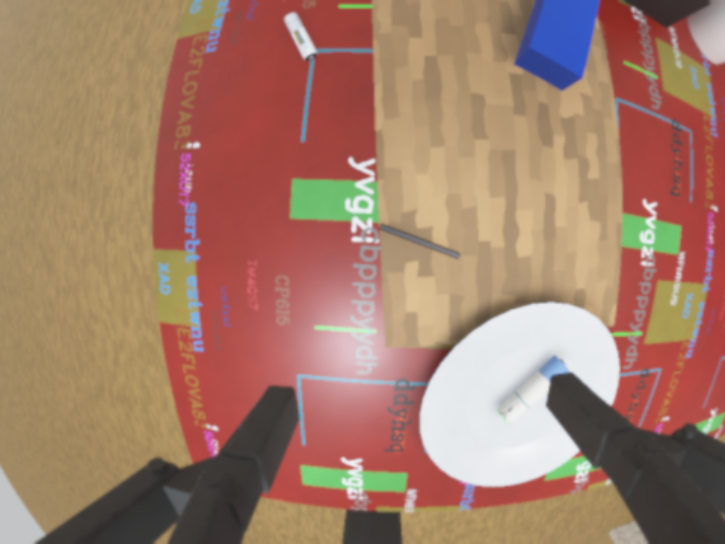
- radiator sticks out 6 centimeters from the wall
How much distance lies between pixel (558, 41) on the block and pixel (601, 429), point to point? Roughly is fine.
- ~24 centimeters.
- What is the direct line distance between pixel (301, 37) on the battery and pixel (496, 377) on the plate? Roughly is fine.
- ~30 centimeters.
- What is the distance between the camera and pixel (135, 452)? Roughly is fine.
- ~112 centimeters.
